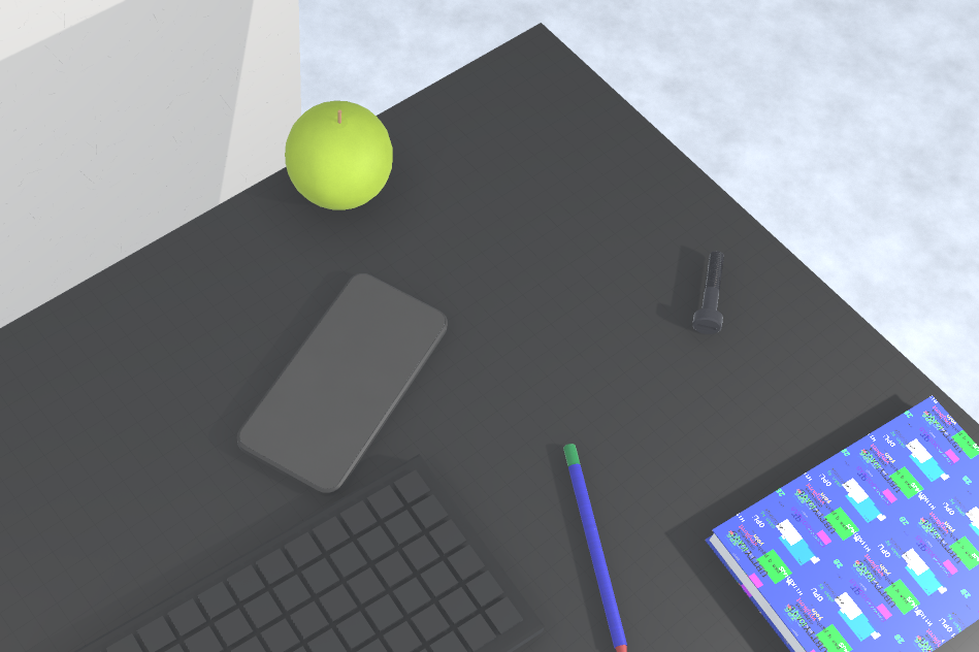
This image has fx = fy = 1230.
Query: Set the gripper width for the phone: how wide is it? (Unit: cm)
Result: 7.3 cm
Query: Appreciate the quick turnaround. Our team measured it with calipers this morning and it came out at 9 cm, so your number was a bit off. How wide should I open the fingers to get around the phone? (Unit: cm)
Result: 9 cm
